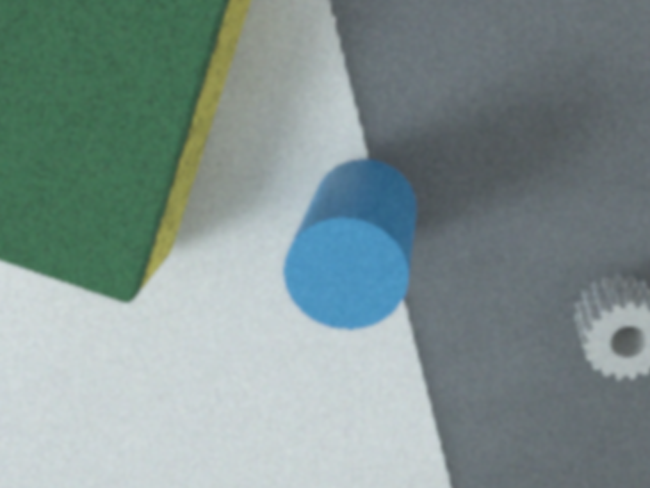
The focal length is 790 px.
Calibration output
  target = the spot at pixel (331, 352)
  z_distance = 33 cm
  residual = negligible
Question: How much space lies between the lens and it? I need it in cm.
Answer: 33 cm

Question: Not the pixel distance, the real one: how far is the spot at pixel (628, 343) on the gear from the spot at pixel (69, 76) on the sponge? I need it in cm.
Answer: 22 cm

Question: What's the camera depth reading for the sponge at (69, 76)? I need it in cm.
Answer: 26 cm

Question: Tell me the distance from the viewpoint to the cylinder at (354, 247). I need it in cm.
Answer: 24 cm

